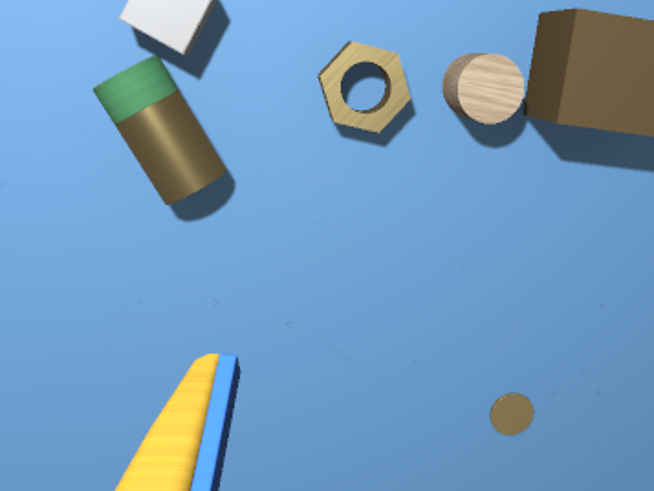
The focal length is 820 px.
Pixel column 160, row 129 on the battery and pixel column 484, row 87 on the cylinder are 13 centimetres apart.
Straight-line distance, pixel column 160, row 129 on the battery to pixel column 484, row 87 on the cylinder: 13 centimetres.
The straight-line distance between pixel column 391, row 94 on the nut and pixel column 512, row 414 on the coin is 17 centimetres.
